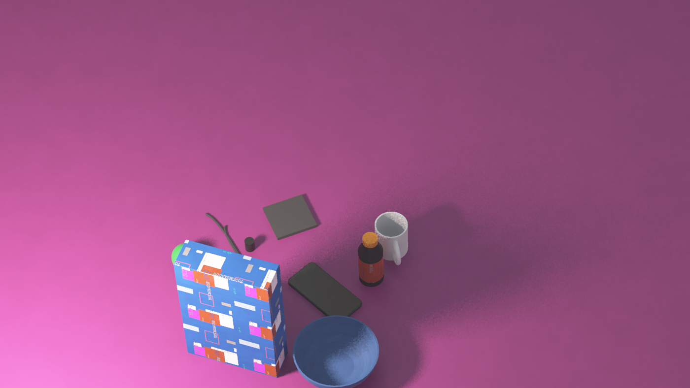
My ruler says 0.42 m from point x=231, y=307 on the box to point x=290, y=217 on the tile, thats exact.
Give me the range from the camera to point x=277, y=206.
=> Point x=277, y=206 is at a depth of 4.2 m.
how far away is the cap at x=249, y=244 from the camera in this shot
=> The distance from the camera to the cap at x=249, y=244 is 4.12 m.
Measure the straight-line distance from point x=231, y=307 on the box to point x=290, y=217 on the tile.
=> The 3D distance between point x=231, y=307 on the box and point x=290, y=217 on the tile comes to 0.42 m.
